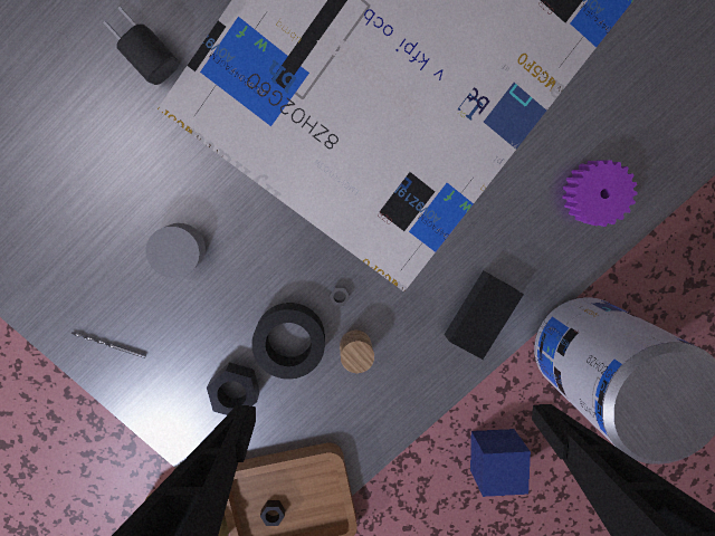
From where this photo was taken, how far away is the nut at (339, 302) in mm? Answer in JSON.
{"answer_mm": 390}
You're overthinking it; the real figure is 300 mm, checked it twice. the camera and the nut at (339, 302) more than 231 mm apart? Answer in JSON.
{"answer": true}
